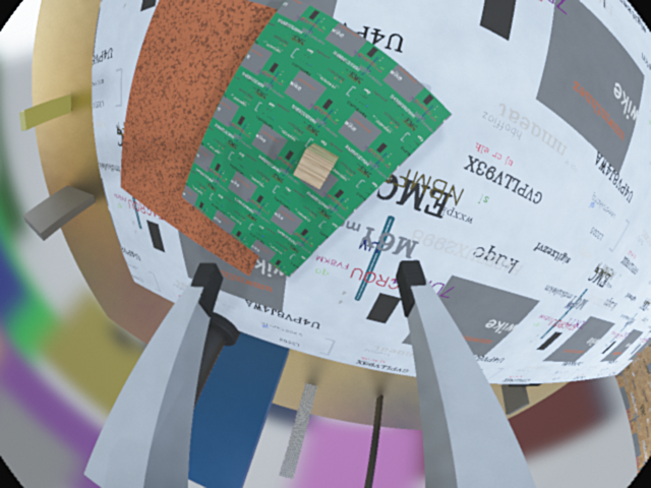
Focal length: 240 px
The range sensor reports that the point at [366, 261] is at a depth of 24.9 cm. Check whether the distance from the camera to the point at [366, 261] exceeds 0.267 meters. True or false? false
